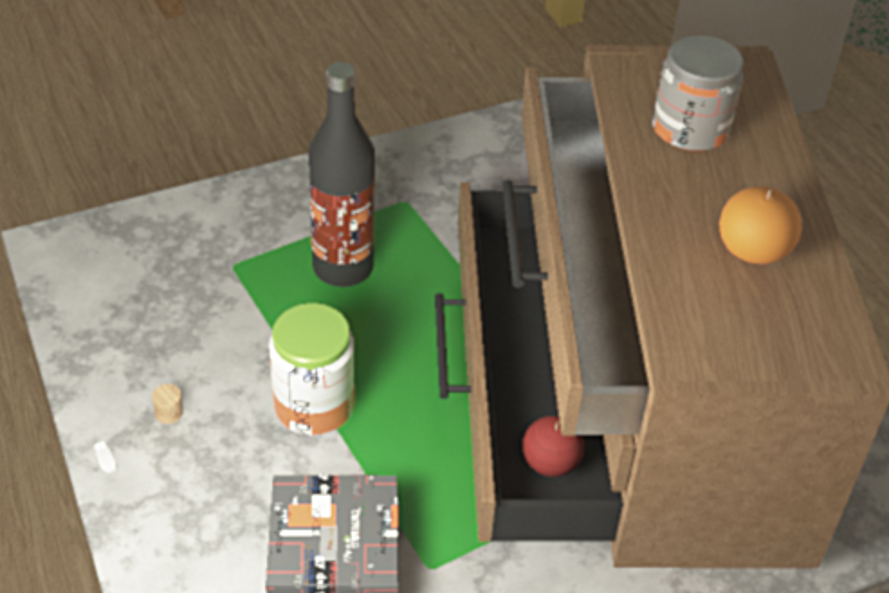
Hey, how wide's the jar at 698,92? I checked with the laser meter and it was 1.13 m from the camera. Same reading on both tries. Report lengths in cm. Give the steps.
Depth ~ 113.0 cm (your figure)
Edges: (658, 85), (736, 100)
Size in pixels = sqrt((736 - 658)**2 + (100 - 85)**2) = 79 px
Focal length ~ 1350 px
Actual size = depth * size in pixels / focal length = 113.0 * 79 / 1350 = 6.6 cm
